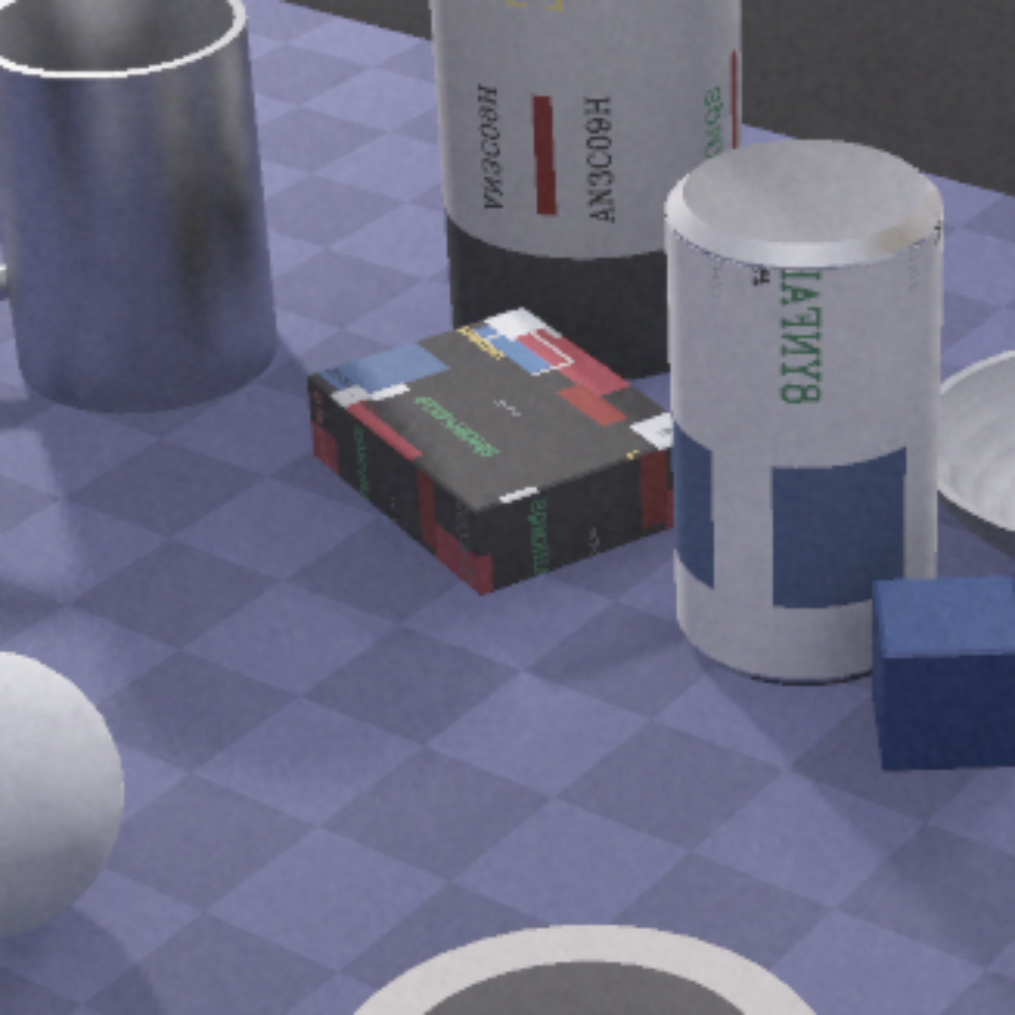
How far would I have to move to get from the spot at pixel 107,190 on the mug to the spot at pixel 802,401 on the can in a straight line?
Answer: approximately 24.1 centimetres
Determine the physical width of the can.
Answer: approximately 6.4 centimetres
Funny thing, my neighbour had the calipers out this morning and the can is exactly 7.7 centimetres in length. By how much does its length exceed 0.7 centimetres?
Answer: 7 centimetres
